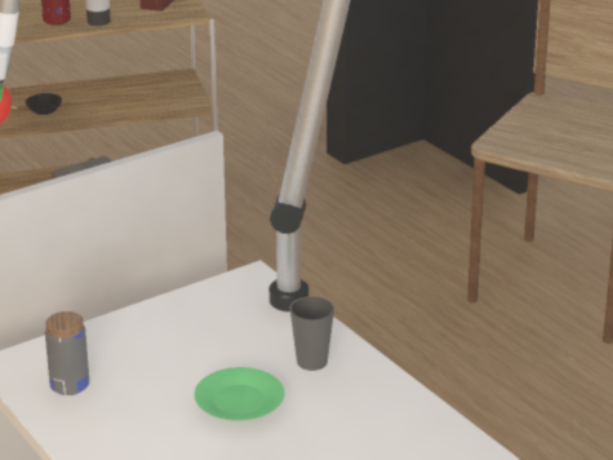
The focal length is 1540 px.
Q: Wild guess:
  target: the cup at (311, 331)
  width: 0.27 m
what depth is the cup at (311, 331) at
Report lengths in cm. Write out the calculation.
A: True span ≈ 6.3 cm
Edges: (293, 333), (331, 333)
Span in the image = 331 - 293 = 38 px
Distance from the camera = focal length · true span / span in the image = 1540 · 6.3 / 38 = 255.3 cm
